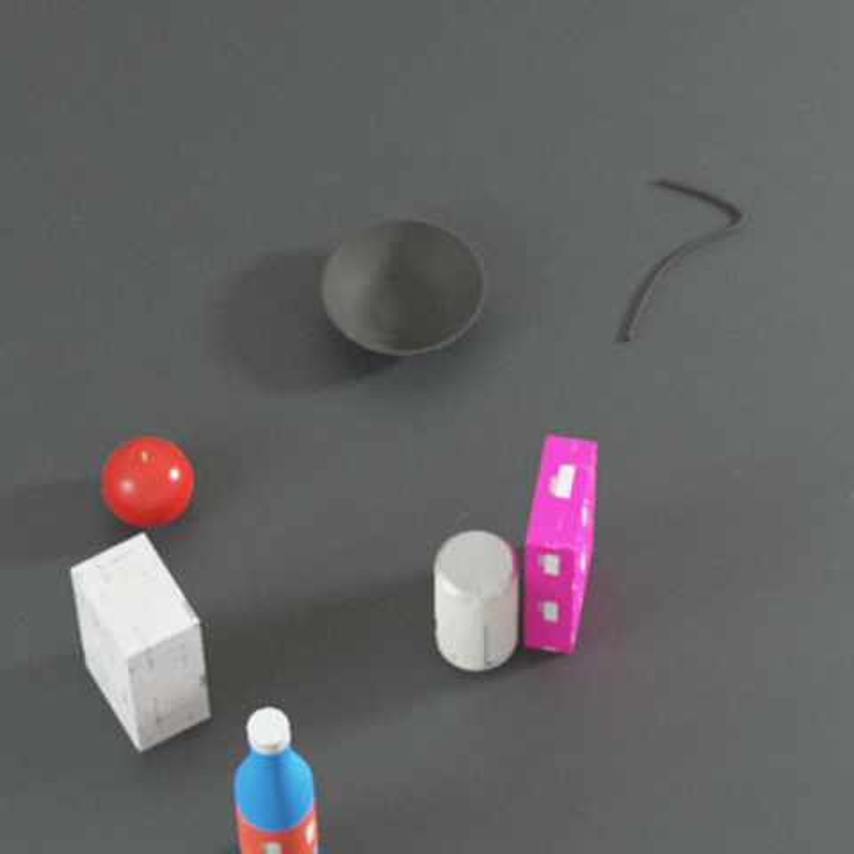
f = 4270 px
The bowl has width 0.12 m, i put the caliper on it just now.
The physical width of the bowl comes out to 0.12 m.
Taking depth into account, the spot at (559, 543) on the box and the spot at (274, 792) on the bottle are 0.27 m apart.
